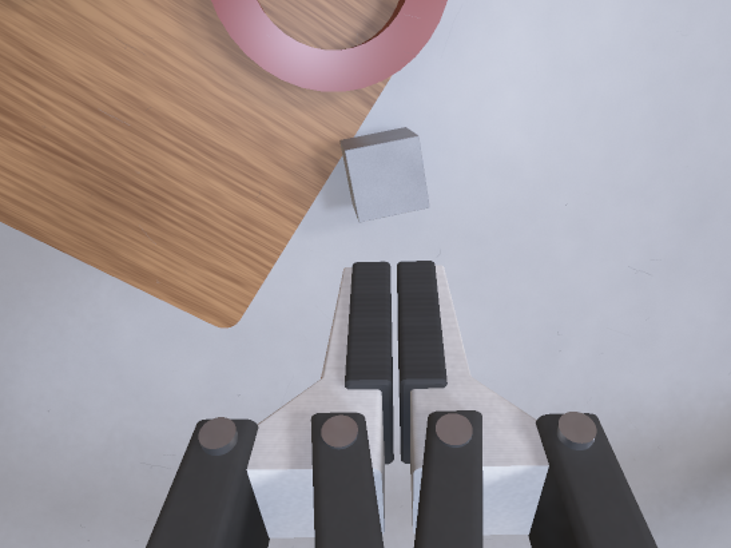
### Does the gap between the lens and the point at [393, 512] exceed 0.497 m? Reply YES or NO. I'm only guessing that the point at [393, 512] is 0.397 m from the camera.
NO

